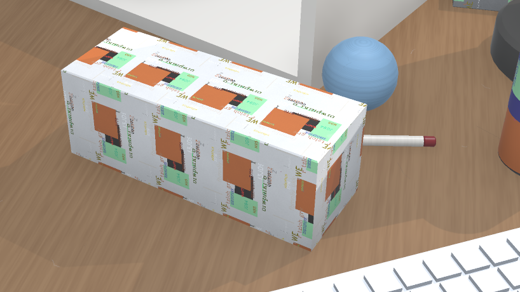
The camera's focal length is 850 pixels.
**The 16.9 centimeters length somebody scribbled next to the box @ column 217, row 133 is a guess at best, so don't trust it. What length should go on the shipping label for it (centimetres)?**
20.7 centimeters.

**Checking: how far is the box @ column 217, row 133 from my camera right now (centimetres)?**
51.7 centimeters.

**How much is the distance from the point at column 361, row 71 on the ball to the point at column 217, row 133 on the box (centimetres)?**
14.7 centimeters.

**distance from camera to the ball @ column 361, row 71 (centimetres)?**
61.2 centimeters.

